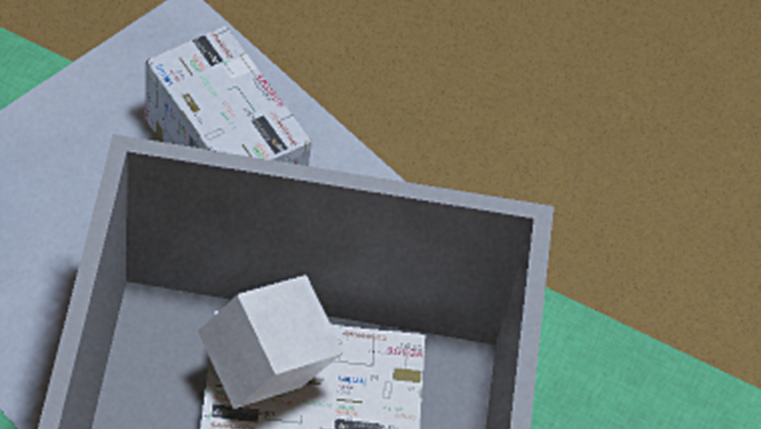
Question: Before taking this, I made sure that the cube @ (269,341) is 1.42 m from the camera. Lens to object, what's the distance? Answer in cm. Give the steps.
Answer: Depth ≈ 142.0 cm (from the question)
So the depth is 142.0 cm.
